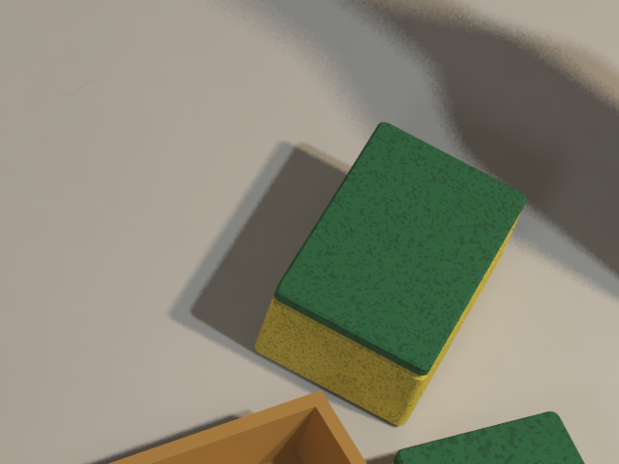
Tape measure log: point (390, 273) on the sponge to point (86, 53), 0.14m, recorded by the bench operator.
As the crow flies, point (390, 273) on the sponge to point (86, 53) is 0.14m.
